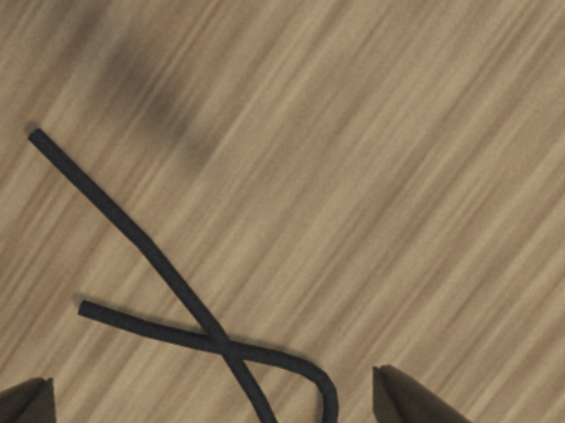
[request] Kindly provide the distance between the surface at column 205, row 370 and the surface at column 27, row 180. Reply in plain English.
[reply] From the surface at column 205, row 370 to the surface at column 27, row 180 it is 90 millimeters.
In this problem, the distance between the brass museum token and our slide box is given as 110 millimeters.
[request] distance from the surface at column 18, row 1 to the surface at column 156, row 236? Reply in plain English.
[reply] Taking depth into account, the surface at column 18, row 1 and the surface at column 156, row 236 are 89 millimeters apart.
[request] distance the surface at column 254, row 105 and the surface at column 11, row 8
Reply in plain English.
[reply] Straight-line distance, the surface at column 254, row 105 to the surface at column 11, row 8: 85 millimeters.
